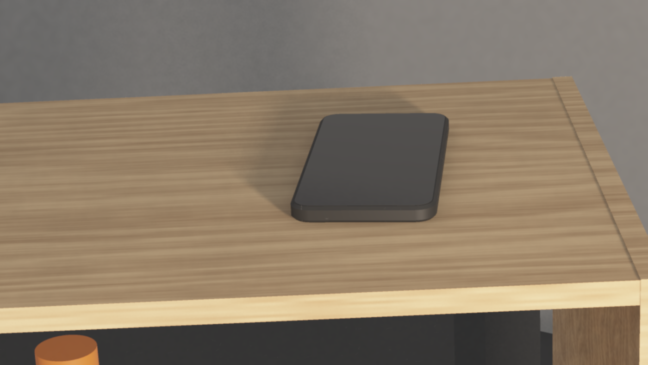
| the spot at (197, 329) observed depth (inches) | 153.3 |
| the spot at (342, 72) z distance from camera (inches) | 152.7 |
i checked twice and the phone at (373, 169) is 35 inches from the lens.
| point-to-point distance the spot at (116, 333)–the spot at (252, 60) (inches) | 28.1 |
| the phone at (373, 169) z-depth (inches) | 35 |
